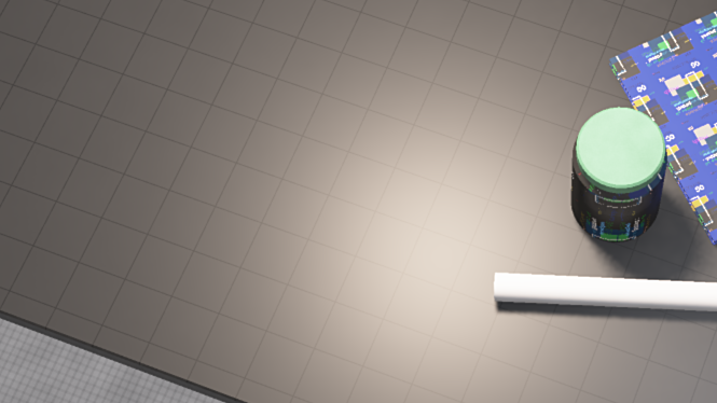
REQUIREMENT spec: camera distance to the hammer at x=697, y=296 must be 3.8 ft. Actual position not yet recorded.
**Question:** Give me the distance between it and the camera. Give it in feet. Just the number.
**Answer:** 4.2

